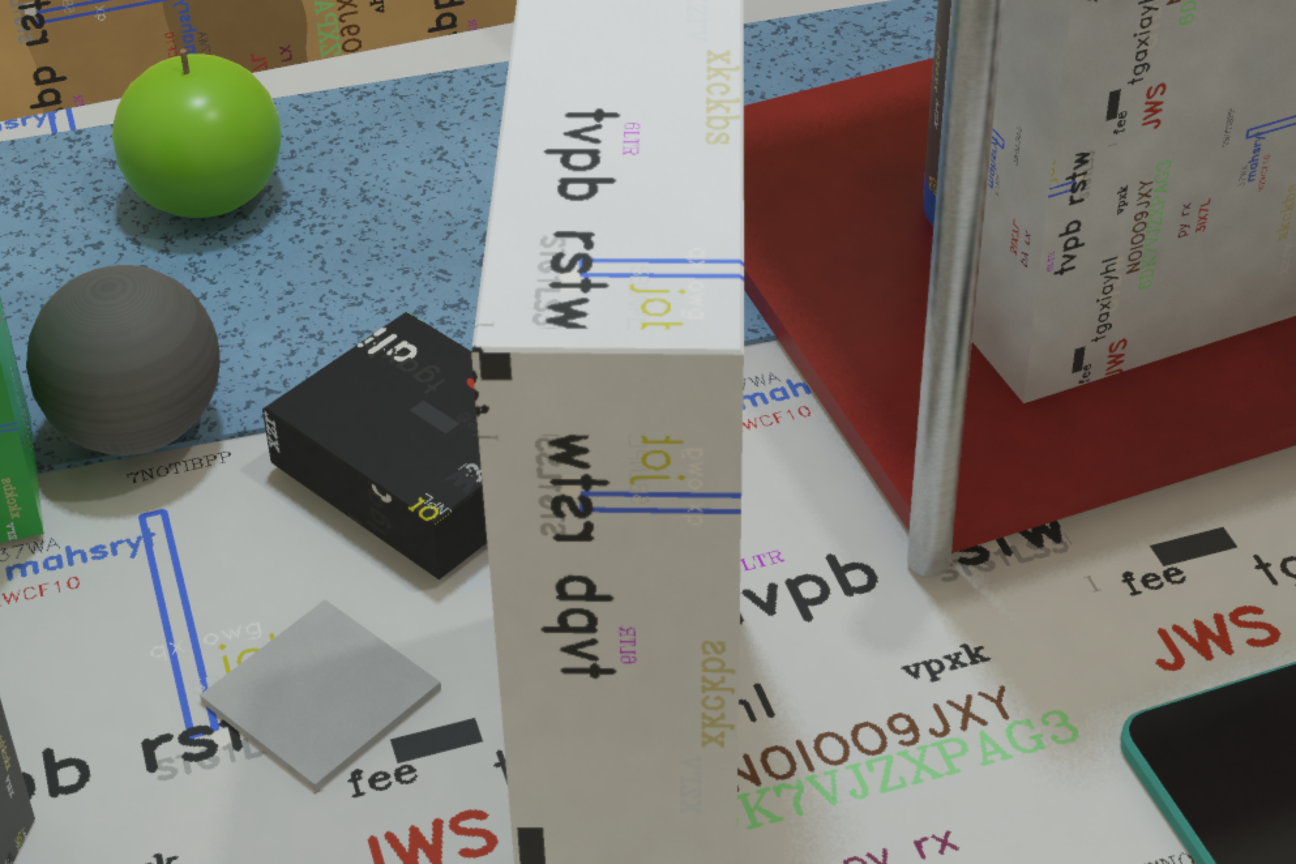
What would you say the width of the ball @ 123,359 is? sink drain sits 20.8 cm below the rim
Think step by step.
Distance ~ 82.3 cm
Endpoints: (55, 427), (190, 293)
Size in pixels = sqrt((190 - 55)**2 + (427 - 293)**2) = 190 px
Focal length ~ 2390 px
Real size = distance * size in pixels / focal length = 82.3 * 190 / 2390 = 6.5 cm
